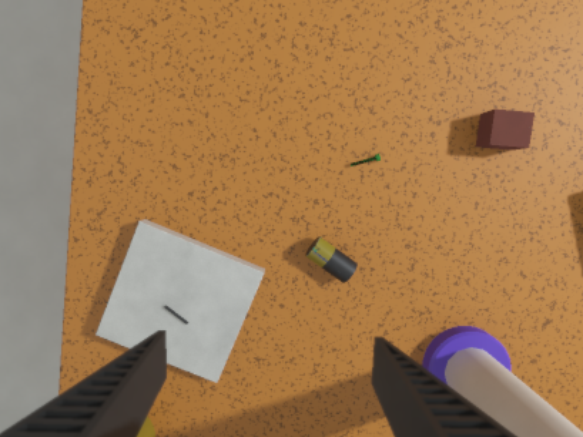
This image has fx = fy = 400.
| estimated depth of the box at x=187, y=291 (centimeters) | 41.4 |
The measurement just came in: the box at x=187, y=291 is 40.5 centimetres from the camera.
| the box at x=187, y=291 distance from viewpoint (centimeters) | 40.5 |
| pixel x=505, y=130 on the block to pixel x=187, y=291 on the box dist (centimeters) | 35 |
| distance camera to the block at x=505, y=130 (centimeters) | 39.3 |
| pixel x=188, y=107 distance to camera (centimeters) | 40.8 |
